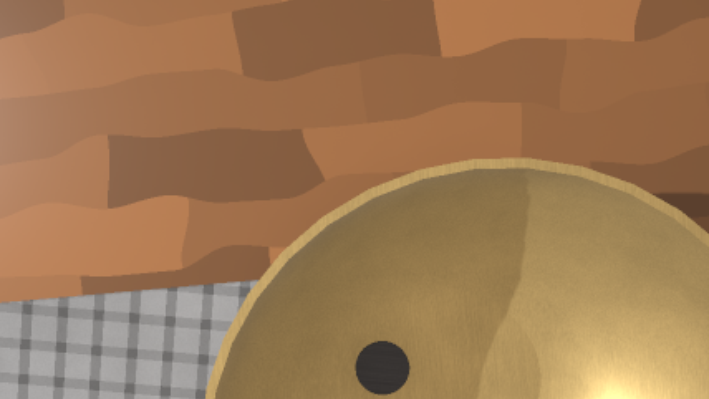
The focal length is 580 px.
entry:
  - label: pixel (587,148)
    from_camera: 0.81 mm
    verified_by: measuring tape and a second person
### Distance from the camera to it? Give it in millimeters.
It looks closer to 250 mm, so I'd double-check that 0.81 mm.

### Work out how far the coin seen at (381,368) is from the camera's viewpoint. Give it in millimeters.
~242 mm

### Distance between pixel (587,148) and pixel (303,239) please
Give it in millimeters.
~140 mm

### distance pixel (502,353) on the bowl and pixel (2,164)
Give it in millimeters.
~228 mm

